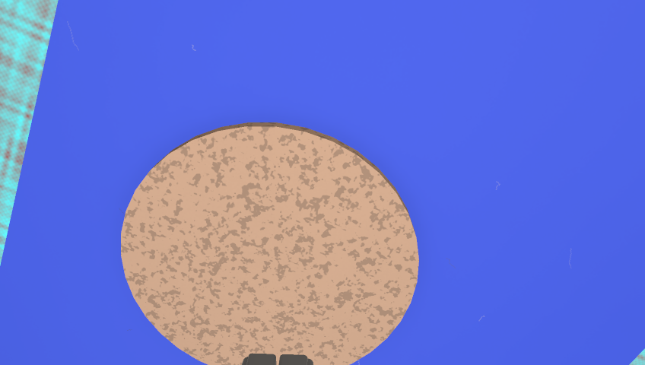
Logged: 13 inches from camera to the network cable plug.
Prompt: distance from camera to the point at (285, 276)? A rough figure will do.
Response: 6 inches

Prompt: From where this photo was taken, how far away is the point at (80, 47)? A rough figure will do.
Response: 5 inches

